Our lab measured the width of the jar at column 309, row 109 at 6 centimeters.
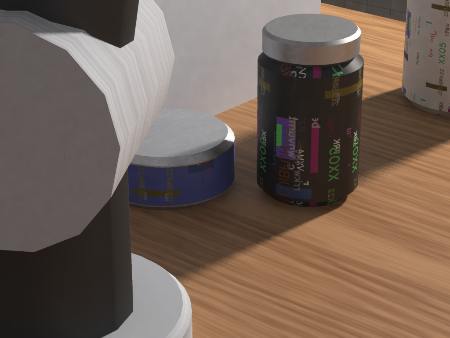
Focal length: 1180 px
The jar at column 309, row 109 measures 6 centimeters across.
